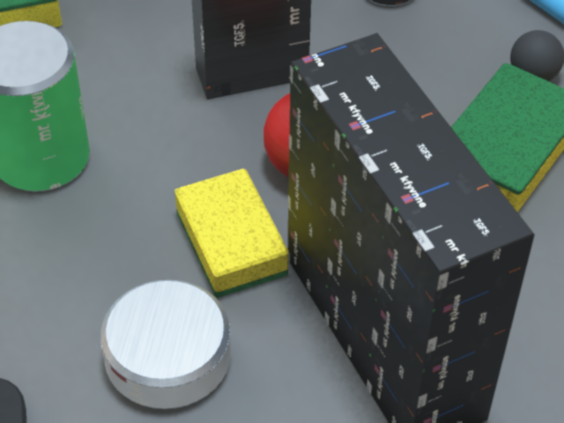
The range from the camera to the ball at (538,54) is 101.4 centimetres.
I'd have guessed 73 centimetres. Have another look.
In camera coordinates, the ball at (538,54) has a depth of 101.4 centimetres.
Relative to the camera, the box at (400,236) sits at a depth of 71.2 centimetres.
